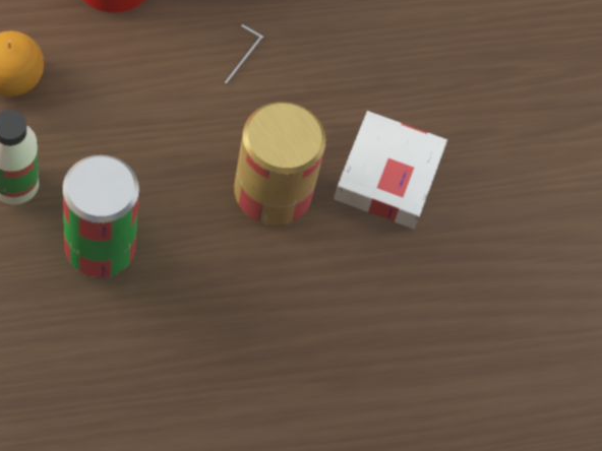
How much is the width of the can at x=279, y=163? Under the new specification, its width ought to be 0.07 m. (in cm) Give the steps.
Depth ≈ 145.4 cm
Edges: (239, 157), (319, 170)
Size in the image = √((319 − 239)² + (170 − 157)²) = 81 px
Focal length ≈ 1630 px
Real size = depth × size in the image ÷ focal length = 145.4 × 81 ÷ 1630 = 7.2 cm
